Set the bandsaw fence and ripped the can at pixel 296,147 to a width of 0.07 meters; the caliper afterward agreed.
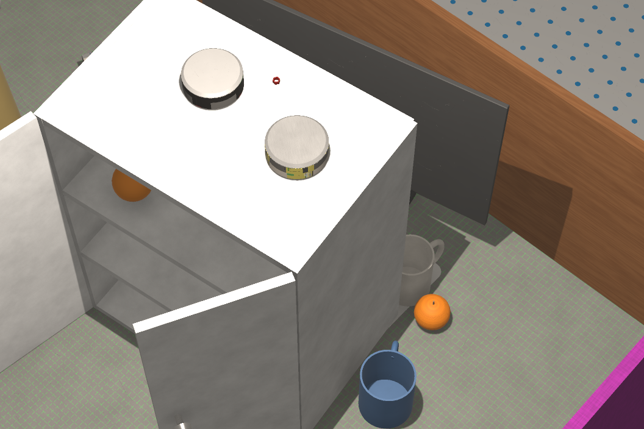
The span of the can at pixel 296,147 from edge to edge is 0.07 meters.
